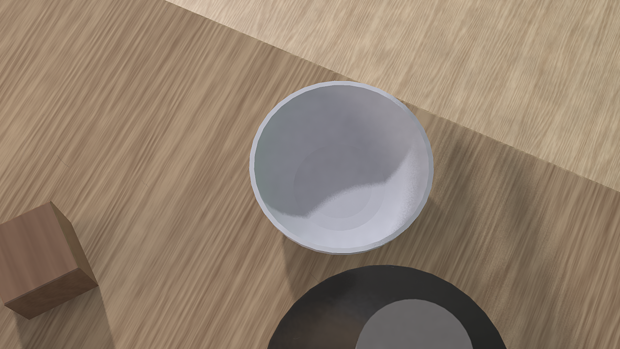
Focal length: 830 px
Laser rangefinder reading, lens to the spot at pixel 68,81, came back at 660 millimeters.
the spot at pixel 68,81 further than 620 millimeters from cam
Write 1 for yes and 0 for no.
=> 1
